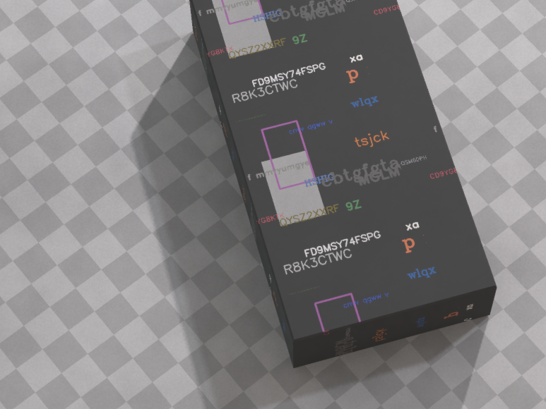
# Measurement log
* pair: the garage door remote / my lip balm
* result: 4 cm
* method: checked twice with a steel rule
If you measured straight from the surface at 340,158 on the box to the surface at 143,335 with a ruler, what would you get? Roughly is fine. I'd say 12 cm.
